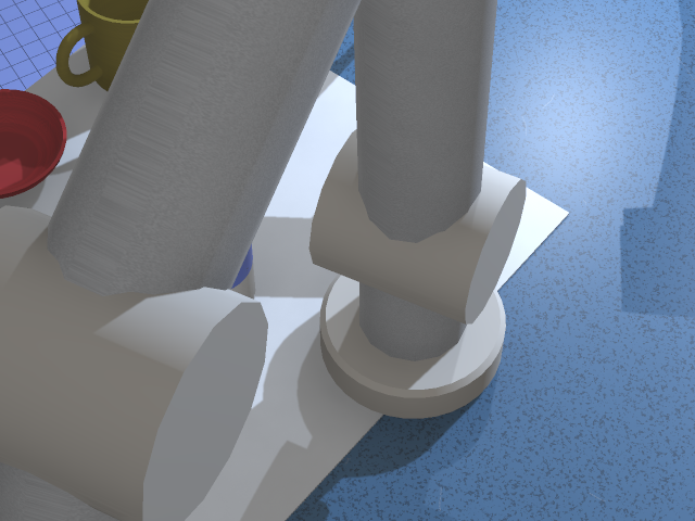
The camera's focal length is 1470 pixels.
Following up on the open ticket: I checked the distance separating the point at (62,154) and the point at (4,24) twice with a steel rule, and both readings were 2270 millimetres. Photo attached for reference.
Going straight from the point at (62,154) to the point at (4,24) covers 2270 millimetres.
